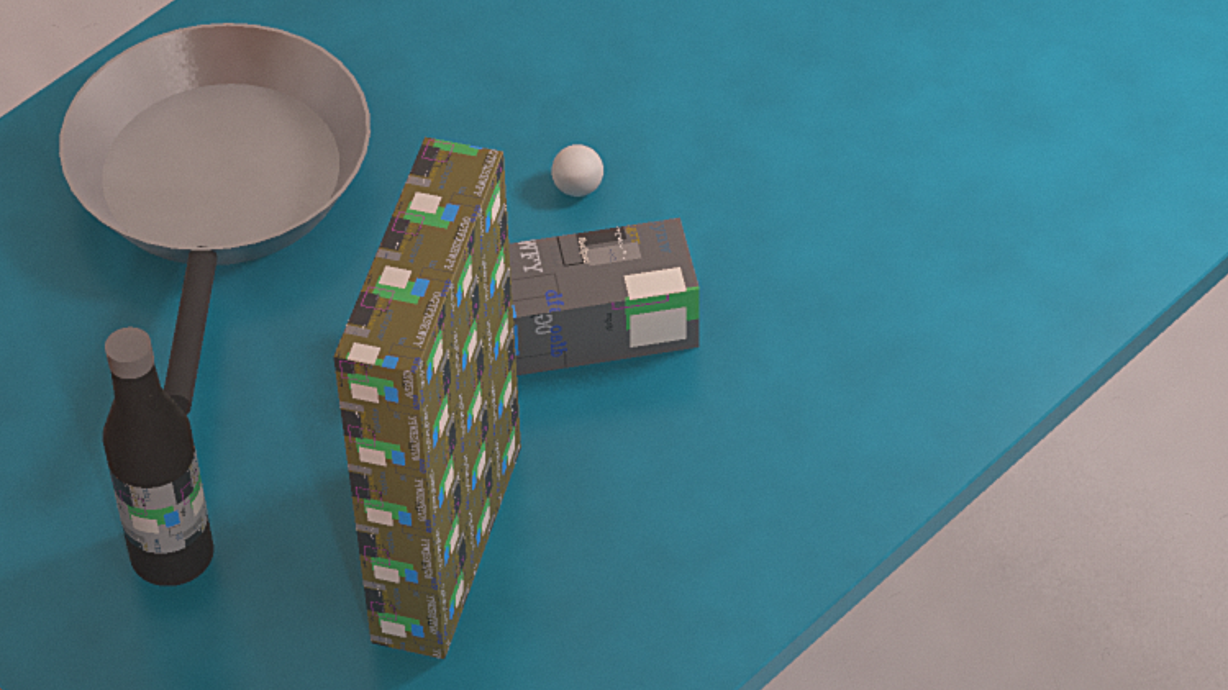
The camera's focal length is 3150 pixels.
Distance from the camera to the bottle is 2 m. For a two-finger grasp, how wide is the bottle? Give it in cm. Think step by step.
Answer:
Depth ≈ 200.0 cm (as stated)
Endpoints: (109, 464), (194, 447)
Size in the image = √((194 − 109)² + (464 − 447)²) = 87 px
Physical size = depth × size in the image / focal length = 200.0 × 87 / 3150 = 5.5 cm
